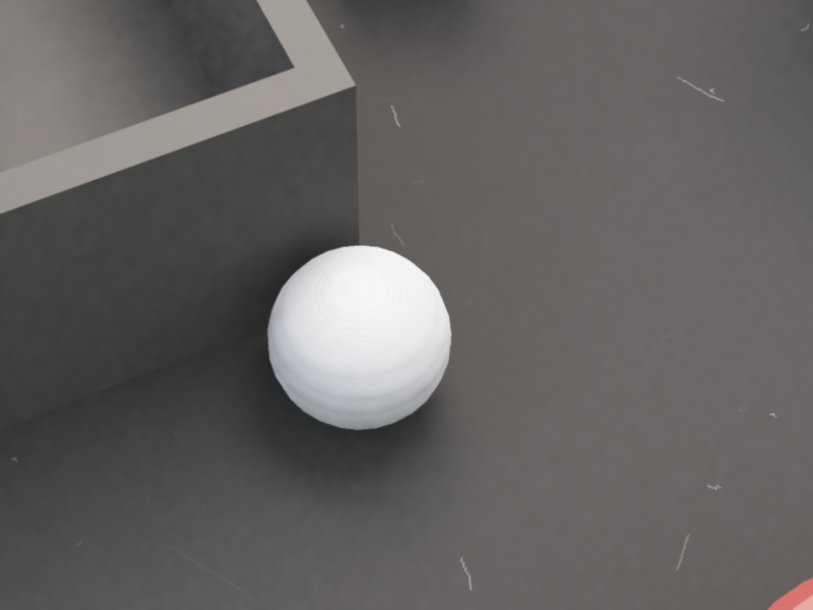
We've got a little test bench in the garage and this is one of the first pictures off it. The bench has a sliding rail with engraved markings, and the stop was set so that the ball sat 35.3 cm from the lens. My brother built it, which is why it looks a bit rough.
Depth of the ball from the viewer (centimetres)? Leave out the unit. 35.3
